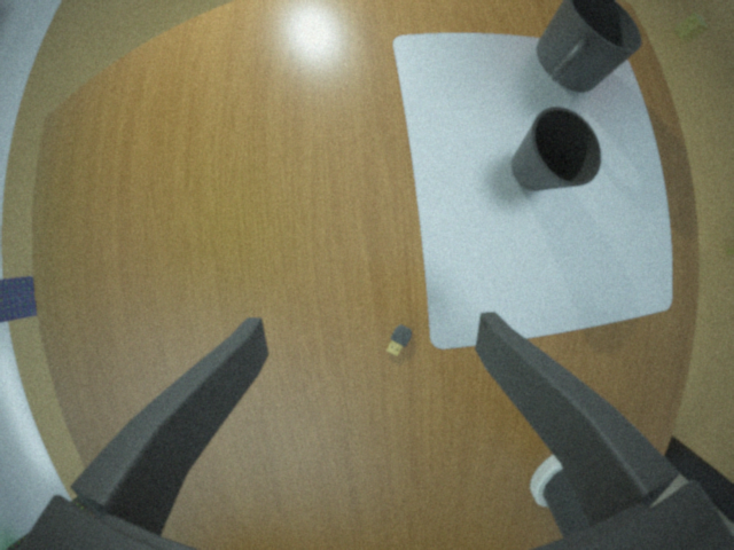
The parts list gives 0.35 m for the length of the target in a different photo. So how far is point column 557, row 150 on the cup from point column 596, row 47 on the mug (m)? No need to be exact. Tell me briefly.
Straight line: 0.12 m.
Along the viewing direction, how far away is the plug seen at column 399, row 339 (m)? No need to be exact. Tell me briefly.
0.29 m from the camera.
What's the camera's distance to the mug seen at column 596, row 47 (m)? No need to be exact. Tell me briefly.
0.17 m.
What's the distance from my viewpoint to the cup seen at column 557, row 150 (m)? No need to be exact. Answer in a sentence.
Its depth is about 0.24 m.
